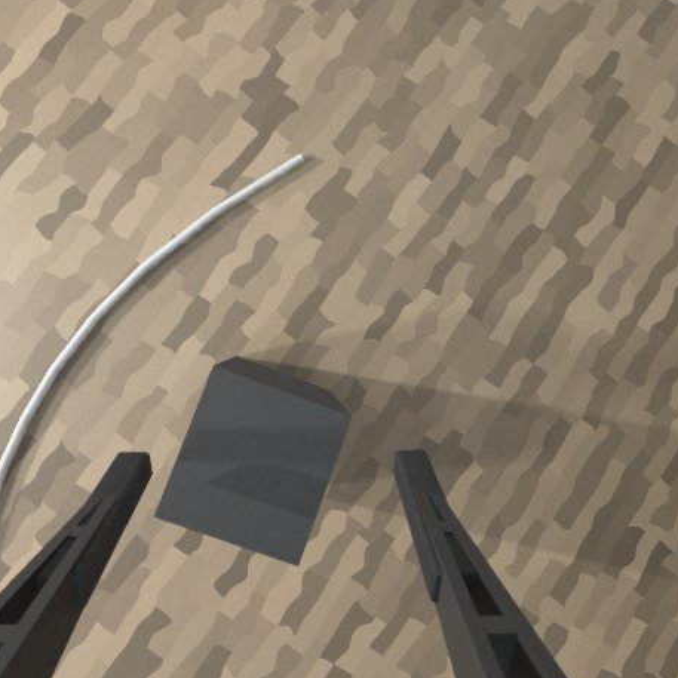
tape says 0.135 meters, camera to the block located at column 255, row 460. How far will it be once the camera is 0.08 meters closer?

0.055 meters

